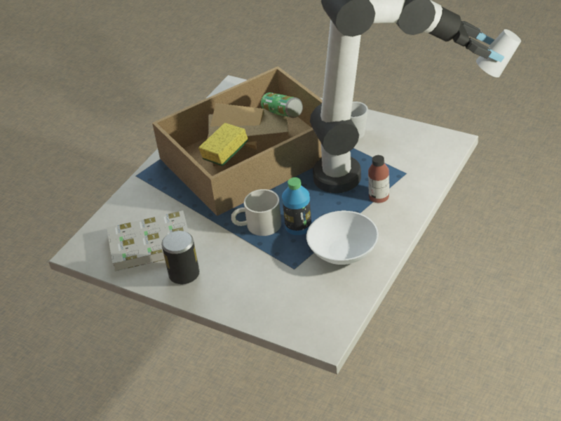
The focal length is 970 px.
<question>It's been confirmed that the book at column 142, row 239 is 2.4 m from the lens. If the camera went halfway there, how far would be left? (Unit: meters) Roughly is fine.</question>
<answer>1.2 m</answer>
